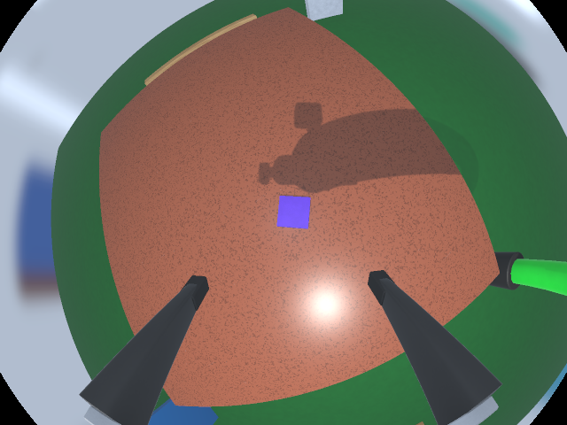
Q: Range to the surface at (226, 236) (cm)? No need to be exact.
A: 38 cm.
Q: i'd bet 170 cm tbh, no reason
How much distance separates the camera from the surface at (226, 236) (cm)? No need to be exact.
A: 38 cm.
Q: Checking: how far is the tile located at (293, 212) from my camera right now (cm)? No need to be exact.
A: 36 cm.
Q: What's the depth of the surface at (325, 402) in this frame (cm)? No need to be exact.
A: 99 cm.
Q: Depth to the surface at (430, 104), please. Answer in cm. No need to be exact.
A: 117 cm.
